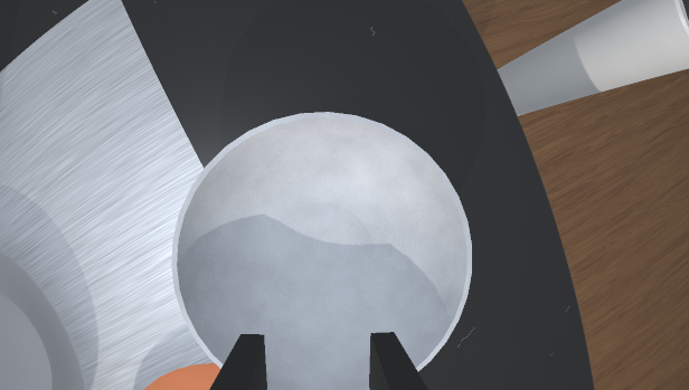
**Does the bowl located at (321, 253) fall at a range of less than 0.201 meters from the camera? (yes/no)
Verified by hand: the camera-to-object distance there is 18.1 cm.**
Yes

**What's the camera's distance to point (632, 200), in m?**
0.947 meters

